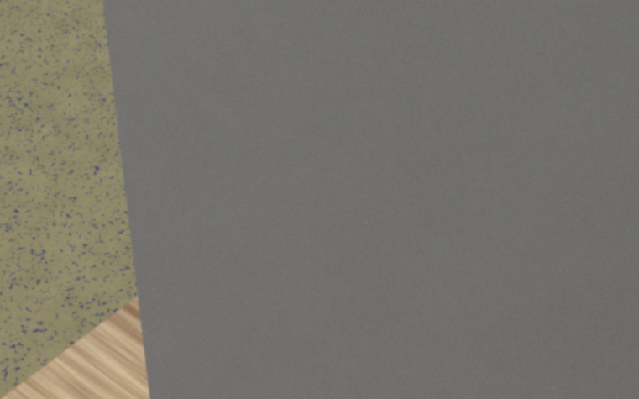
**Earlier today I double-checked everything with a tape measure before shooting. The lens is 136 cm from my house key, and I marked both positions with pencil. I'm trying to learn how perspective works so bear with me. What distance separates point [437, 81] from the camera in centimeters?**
Around 25.2 centimeters.

